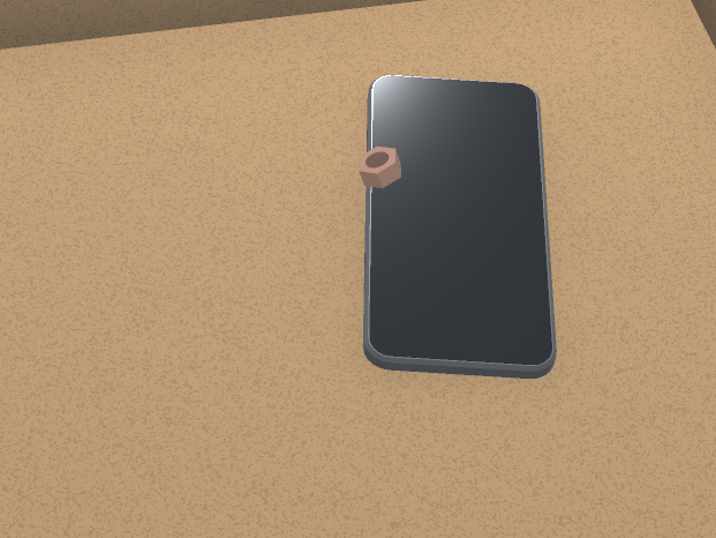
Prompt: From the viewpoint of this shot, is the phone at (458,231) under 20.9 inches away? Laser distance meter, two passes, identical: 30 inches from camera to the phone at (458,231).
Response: No

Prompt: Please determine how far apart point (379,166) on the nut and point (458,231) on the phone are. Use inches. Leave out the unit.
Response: 1.7

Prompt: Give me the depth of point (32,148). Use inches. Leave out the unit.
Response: 30.9

